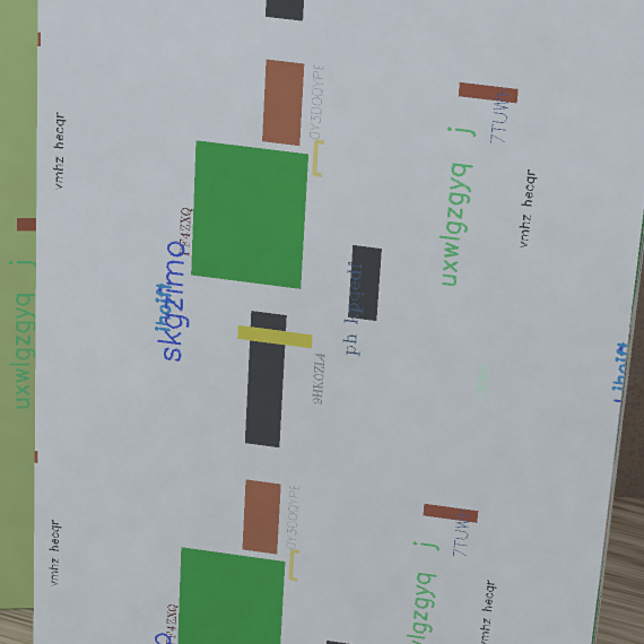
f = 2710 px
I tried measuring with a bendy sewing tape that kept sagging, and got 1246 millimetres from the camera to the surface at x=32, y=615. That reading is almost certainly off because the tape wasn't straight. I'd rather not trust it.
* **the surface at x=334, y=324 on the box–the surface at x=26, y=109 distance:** 90 millimetres
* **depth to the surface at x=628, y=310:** 414 millimetres
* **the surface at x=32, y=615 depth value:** 531 millimetres
